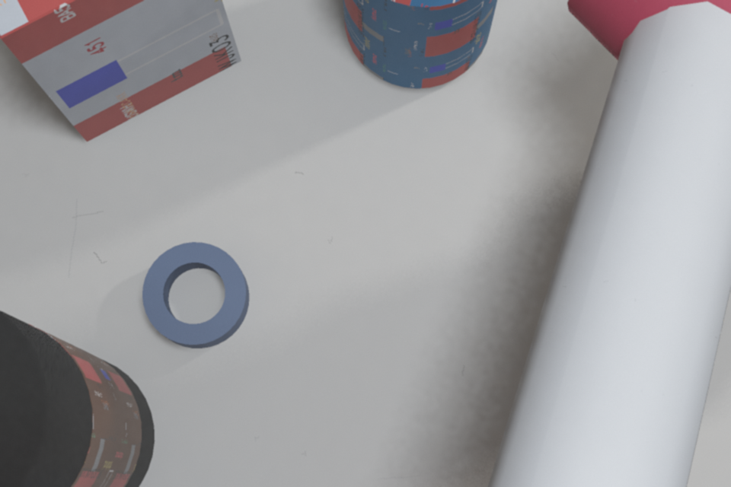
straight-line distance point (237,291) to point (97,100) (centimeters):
12
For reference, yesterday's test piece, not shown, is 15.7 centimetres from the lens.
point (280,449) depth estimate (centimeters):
70.3
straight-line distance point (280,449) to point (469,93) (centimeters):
21.5
